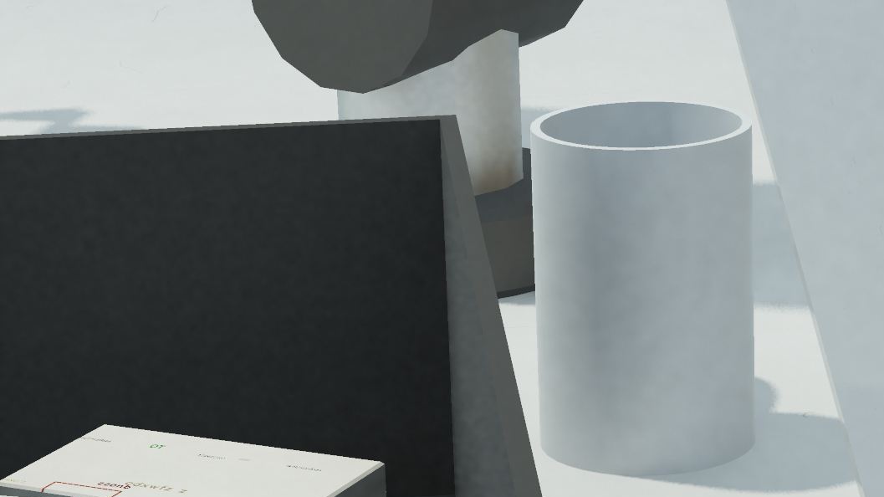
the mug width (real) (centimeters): 6.8
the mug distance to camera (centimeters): 93.9
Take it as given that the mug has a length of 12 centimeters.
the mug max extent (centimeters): 12
